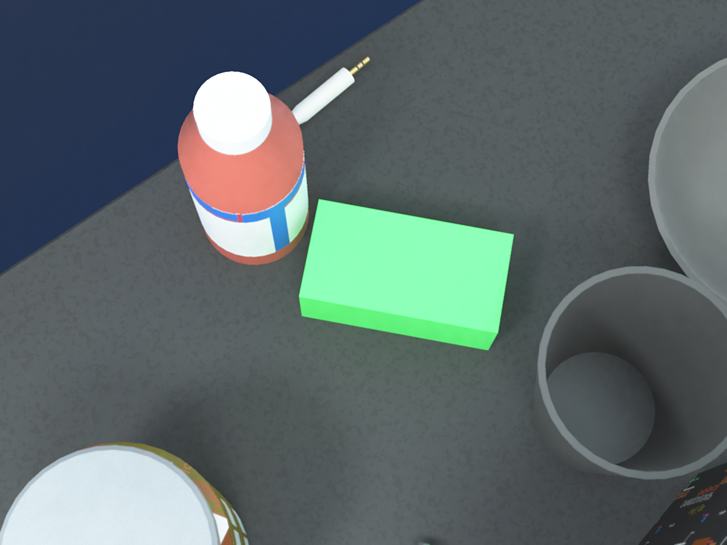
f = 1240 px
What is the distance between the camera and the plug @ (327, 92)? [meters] 0.626 meters
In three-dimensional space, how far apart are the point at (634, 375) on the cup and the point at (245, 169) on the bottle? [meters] 0.219 meters
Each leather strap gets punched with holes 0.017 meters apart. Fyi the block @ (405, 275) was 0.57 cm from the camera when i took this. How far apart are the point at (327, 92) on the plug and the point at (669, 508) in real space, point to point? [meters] 0.262 meters
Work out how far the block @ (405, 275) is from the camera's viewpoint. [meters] 0.57 cm can't be right. It looks like about 0.57 meters.
